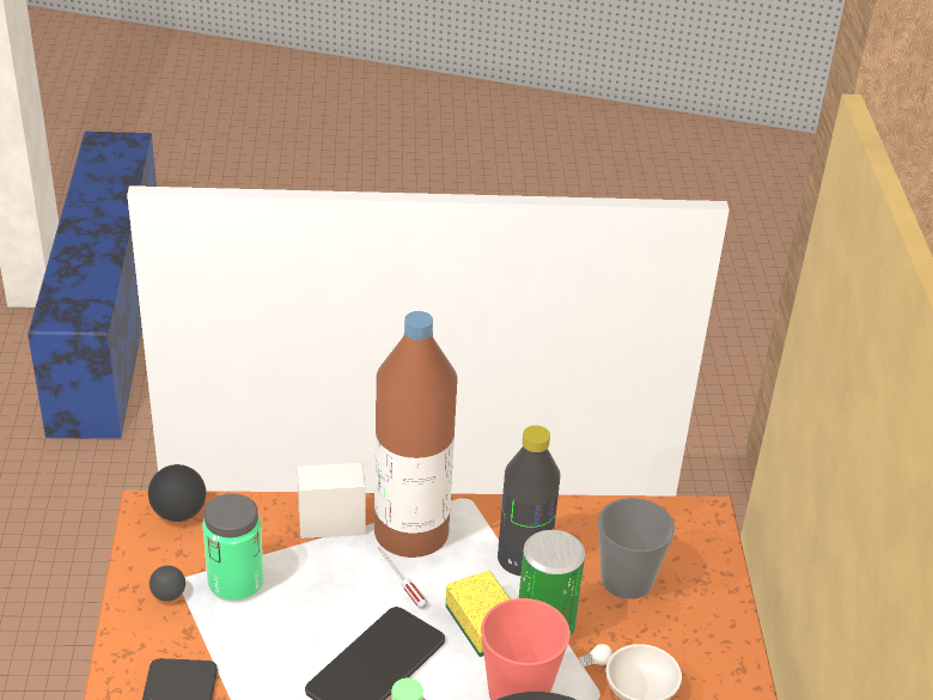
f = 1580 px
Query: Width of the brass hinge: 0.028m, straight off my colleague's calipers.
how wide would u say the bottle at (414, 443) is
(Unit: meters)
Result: 0.08m.
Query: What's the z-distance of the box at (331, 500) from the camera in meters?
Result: 1.81m.
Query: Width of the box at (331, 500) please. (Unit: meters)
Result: 0.08m.
